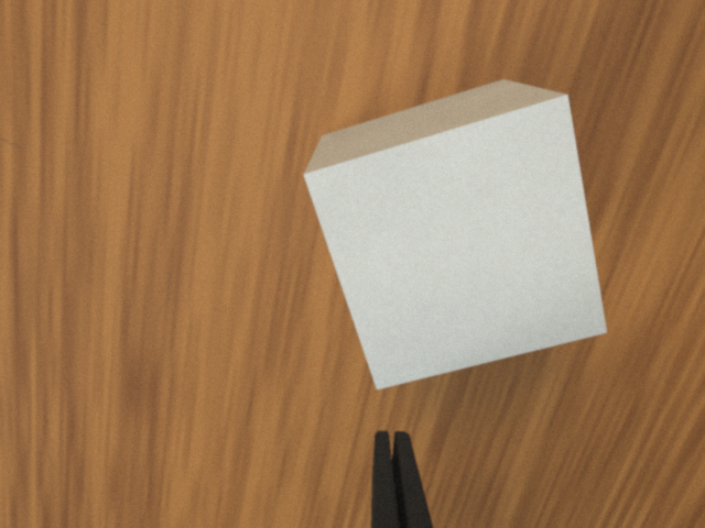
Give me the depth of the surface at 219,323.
About 14.6 centimetres.

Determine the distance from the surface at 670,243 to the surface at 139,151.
About 12.7 centimetres apart.

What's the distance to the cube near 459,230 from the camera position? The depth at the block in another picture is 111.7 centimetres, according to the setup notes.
About 9.2 centimetres.

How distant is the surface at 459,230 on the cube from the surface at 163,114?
It comes to 7.5 centimetres.

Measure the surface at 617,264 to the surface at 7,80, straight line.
roughly 14.7 centimetres

